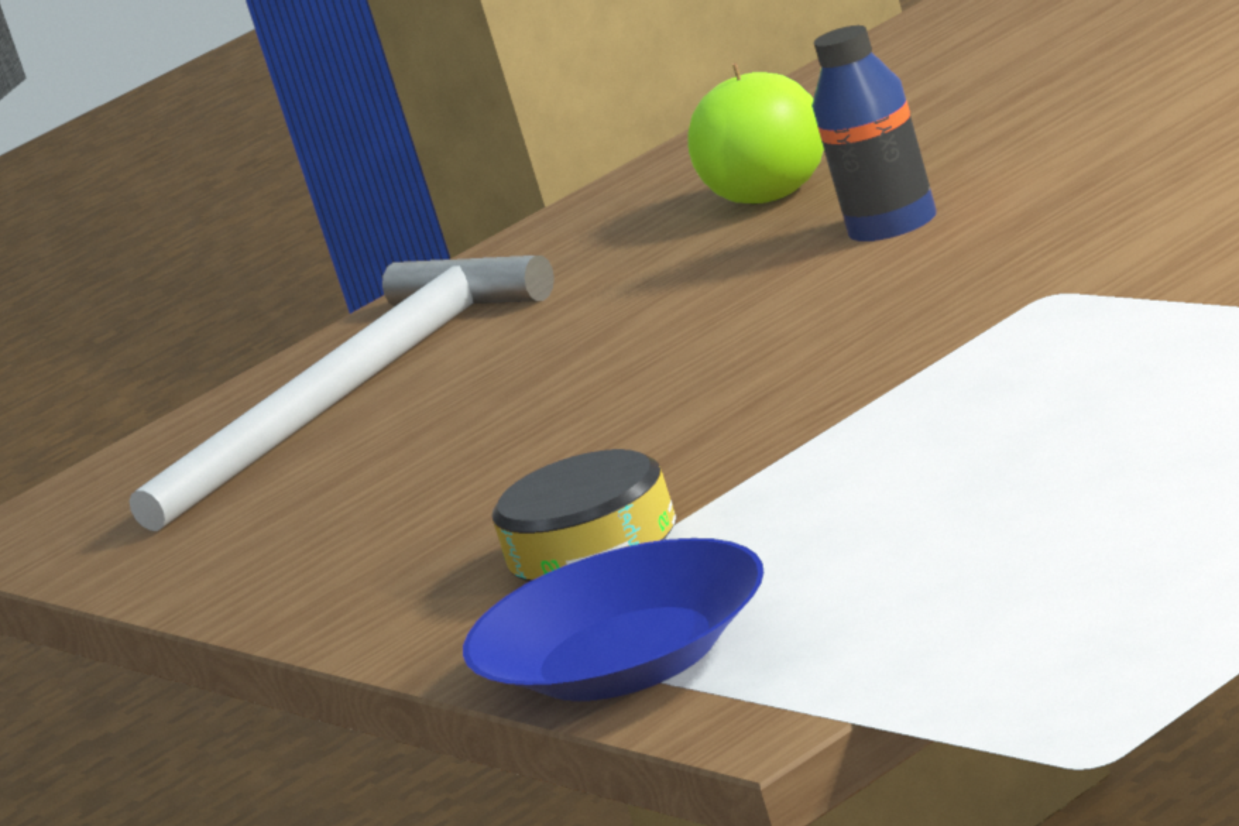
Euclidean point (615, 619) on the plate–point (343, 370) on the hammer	0.45 meters
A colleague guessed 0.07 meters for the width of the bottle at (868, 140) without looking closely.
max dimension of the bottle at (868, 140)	0.12 meters
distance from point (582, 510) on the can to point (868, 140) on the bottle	0.41 meters
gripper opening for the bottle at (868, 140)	0.05 meters
